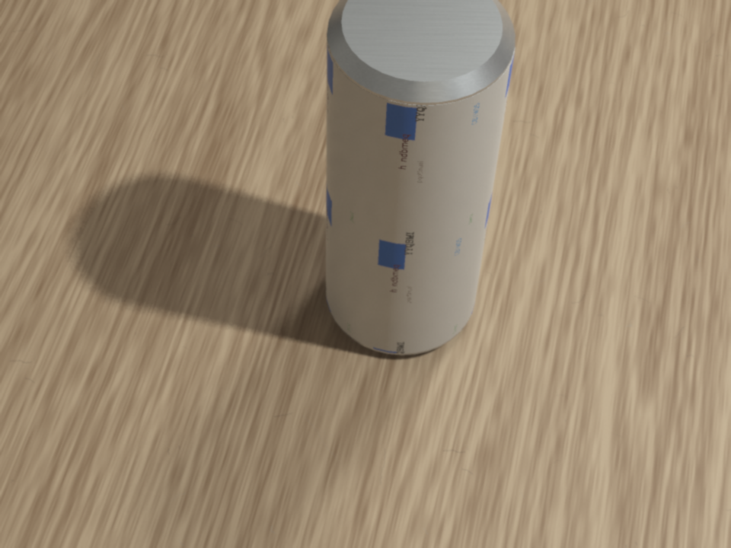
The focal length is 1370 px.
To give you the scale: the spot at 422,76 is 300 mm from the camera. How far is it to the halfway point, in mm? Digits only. 150
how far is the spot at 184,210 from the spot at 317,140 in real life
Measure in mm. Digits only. 49
